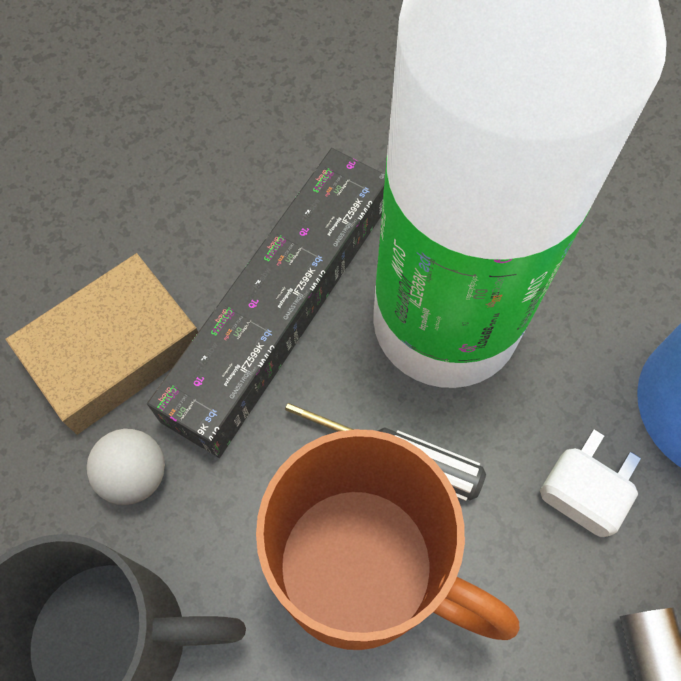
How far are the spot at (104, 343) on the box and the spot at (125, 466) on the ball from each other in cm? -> 7.6 cm
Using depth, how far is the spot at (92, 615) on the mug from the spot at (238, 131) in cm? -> 31 cm
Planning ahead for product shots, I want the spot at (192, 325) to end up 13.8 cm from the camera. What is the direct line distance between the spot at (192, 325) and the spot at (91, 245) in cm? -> 10.2 cm
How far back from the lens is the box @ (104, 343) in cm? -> 44.5 cm
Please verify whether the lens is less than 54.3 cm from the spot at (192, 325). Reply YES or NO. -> YES
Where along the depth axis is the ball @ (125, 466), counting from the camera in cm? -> 40.7 cm
